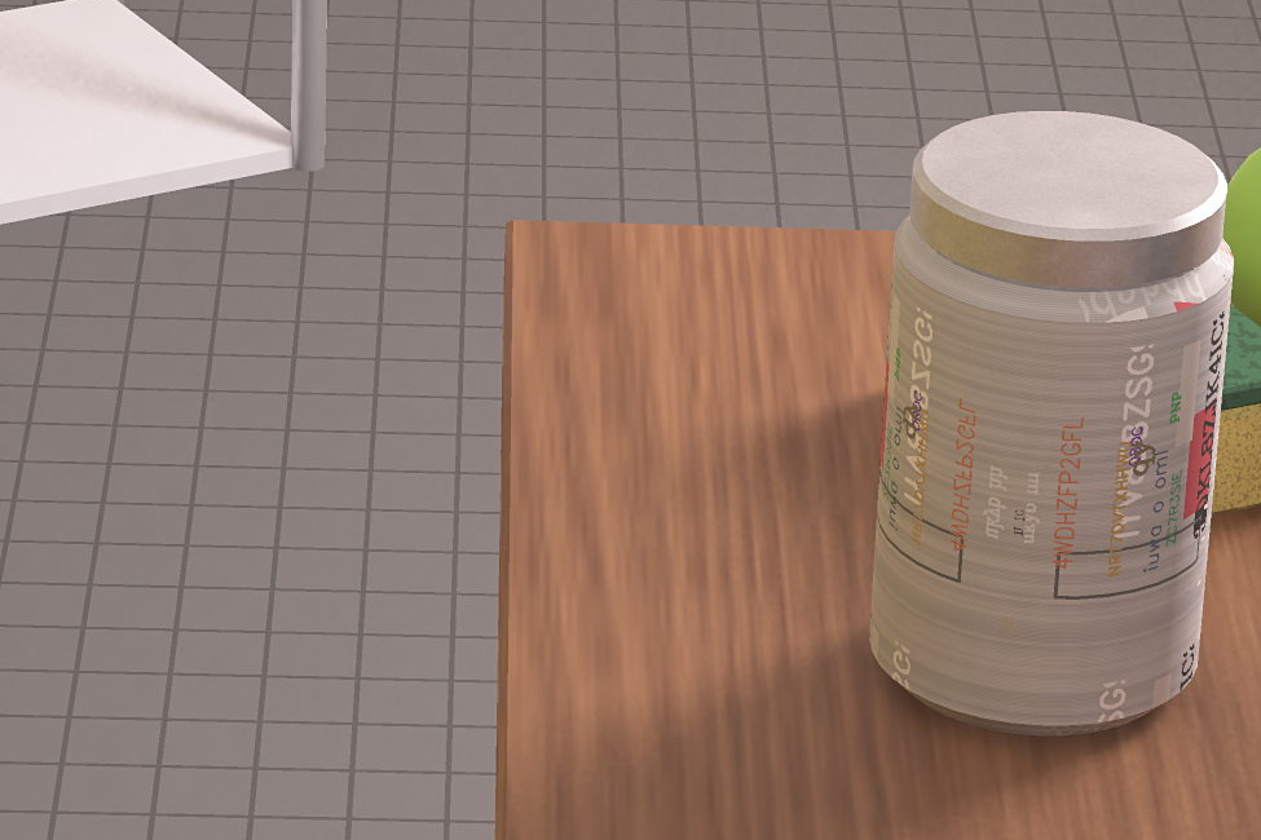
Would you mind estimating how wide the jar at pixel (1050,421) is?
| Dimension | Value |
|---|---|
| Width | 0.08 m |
0.08 m
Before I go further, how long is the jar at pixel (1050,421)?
0.15 m
